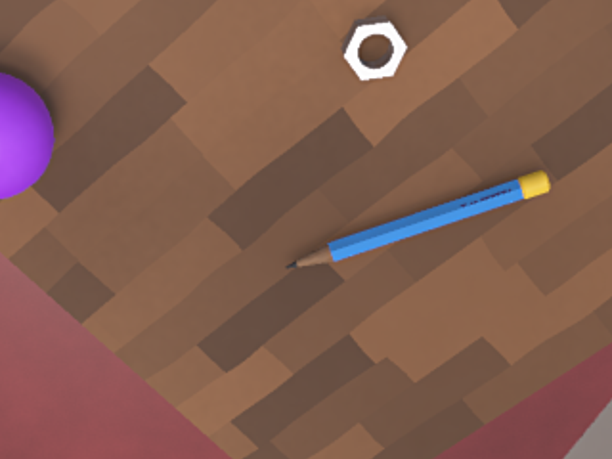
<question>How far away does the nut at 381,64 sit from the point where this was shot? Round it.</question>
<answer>36cm</answer>
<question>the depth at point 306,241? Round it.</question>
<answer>40cm</answer>
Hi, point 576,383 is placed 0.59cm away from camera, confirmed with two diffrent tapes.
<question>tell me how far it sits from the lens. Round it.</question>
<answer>0.59cm can't be right. It looks like about 45cm.</answer>
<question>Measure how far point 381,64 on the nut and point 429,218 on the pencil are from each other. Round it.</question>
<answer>7cm</answer>
